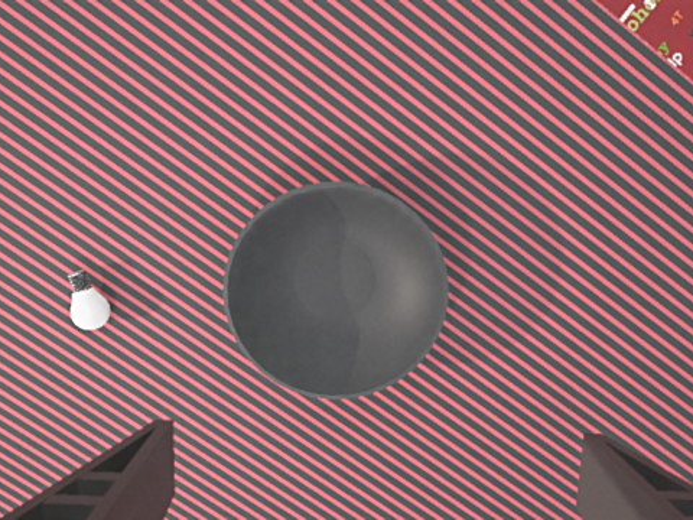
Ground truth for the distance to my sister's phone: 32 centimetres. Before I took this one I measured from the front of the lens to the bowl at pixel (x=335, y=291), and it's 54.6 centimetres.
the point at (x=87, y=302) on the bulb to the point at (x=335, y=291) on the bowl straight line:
21.9 centimetres
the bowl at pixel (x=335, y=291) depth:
54.6 centimetres
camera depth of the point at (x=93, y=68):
50.3 centimetres
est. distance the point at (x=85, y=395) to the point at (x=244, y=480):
17.5 centimetres
